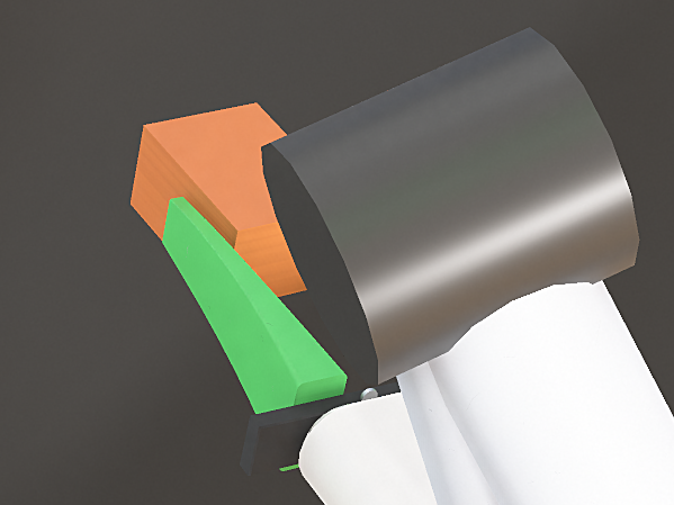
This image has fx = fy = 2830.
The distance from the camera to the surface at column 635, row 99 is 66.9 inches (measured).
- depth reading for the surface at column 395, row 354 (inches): 26.5
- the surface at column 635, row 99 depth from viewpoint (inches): 66.9
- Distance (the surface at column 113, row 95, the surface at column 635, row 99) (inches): 18.7
